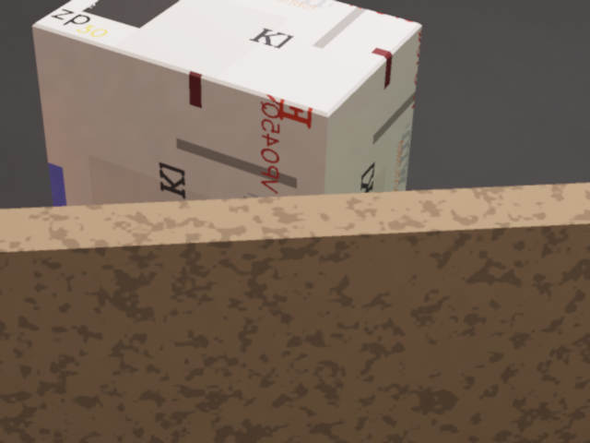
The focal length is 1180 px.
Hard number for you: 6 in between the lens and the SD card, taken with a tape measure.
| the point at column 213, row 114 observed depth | 12.6 in |
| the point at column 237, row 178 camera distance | 12.9 in |
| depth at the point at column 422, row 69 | 26.7 in |
